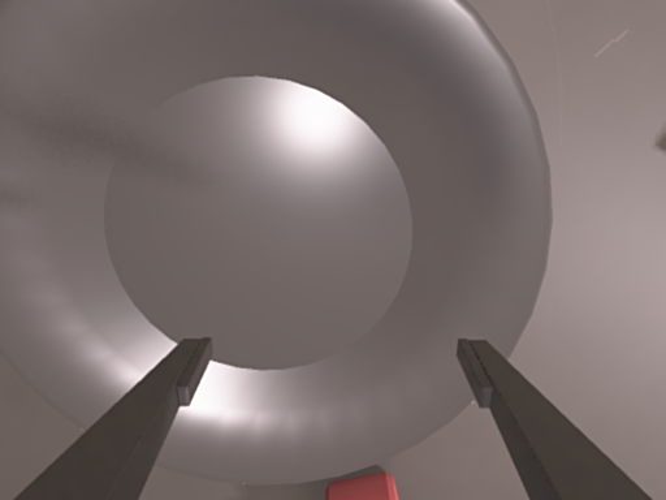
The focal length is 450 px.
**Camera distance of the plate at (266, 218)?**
Around 164 mm.

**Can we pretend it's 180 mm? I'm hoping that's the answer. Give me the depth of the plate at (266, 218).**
Around 164 mm.

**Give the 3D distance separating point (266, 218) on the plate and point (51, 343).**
Around 92 mm.

